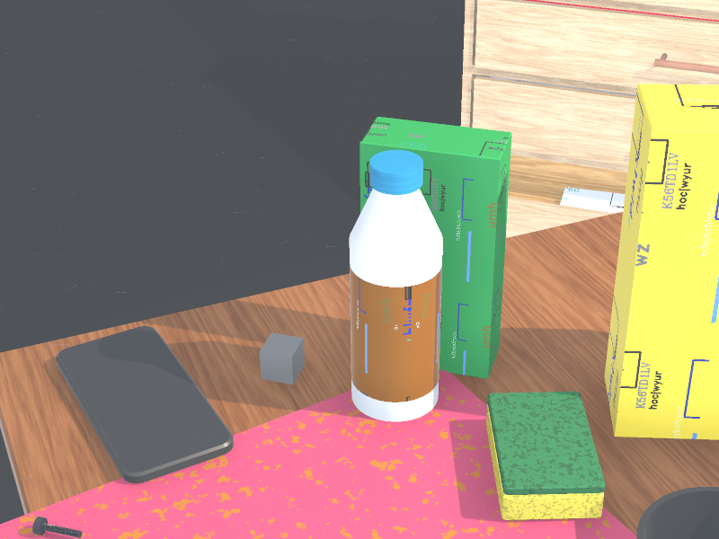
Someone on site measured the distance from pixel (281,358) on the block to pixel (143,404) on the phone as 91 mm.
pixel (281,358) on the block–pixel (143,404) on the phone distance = 91 mm
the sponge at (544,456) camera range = 722 mm
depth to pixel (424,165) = 761 mm
